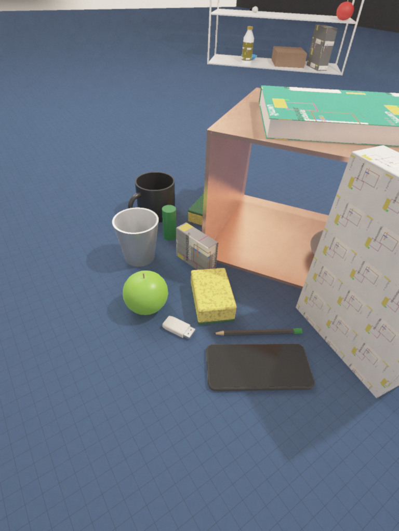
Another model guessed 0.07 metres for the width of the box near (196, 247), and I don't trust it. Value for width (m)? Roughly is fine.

0.09 metres

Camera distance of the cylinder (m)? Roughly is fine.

0.66 metres

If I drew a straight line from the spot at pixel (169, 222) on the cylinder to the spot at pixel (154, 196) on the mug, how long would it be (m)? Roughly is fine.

0.08 metres

